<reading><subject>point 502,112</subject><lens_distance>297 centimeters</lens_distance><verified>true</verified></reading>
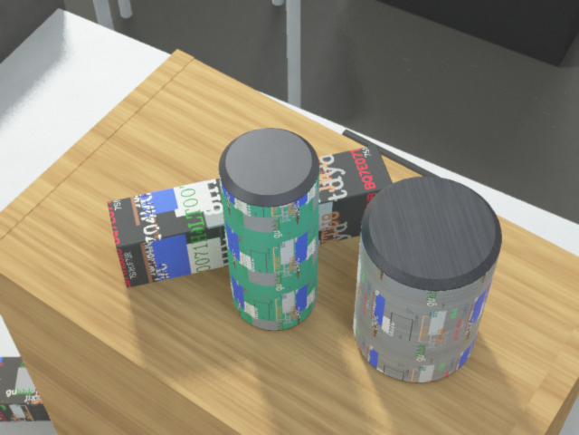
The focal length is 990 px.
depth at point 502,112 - 297 centimeters
